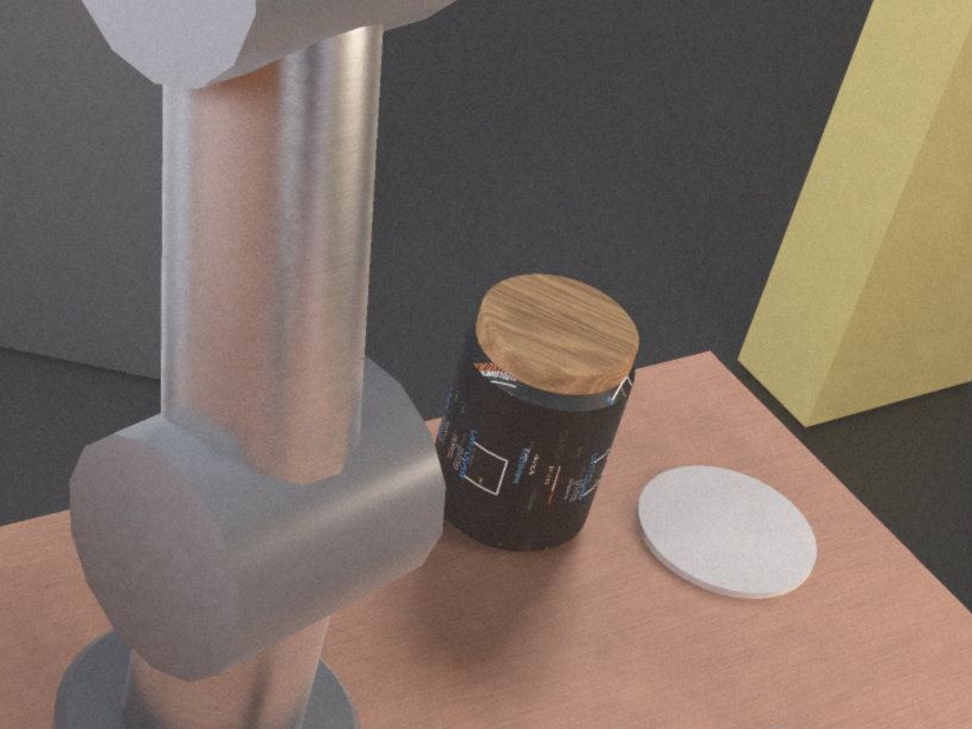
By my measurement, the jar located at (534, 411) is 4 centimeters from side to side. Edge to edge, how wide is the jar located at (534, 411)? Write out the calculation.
Actual span ~ 4.0 cm (from the question)
So the width is 4.0 cm.
